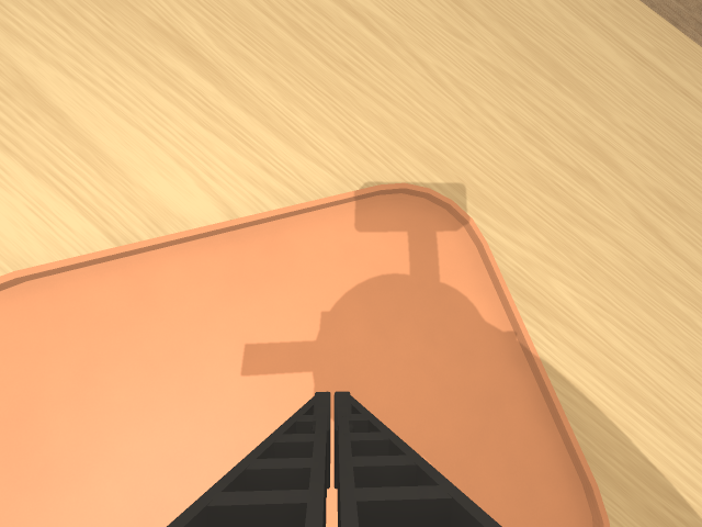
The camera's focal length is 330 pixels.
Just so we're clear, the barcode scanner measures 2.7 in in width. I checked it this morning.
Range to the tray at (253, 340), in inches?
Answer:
The distance from the camera to the tray at (253, 340) is 7.1 in.
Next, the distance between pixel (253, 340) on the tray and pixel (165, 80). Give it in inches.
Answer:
The distance from pixel (253, 340) on the tray to pixel (165, 80) is 7.1 in.
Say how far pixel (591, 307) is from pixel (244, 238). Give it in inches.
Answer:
A straight line from pixel (591, 307) to pixel (244, 238) would be 9.2 in long.
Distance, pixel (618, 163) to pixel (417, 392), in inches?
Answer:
The 3D distance between pixel (618, 163) and pixel (417, 392) comes to 9.8 in.
